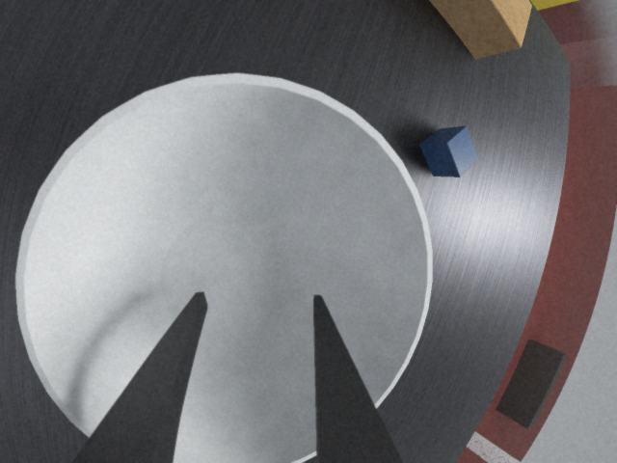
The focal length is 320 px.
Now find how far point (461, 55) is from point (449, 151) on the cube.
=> ~0.093 metres
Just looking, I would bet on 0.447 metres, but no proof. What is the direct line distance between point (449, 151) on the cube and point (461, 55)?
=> ~0.093 metres
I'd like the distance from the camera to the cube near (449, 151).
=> ~0.16 metres
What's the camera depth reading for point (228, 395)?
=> ~0.133 metres
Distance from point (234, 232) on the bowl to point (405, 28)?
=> ~0.16 metres
